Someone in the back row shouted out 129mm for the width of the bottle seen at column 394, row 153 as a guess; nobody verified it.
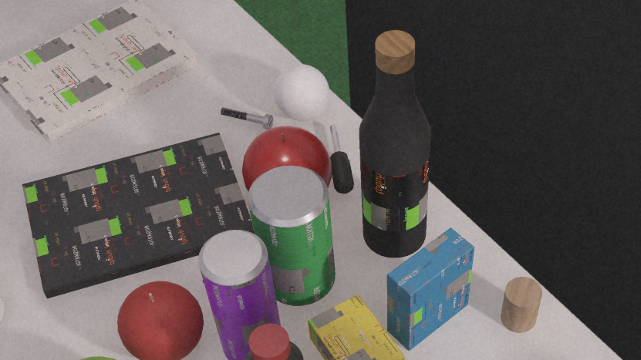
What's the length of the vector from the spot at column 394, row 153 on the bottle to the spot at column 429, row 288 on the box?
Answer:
approx. 113mm
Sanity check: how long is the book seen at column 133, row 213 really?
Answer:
approx. 198mm
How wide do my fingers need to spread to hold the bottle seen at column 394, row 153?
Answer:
approx. 58mm
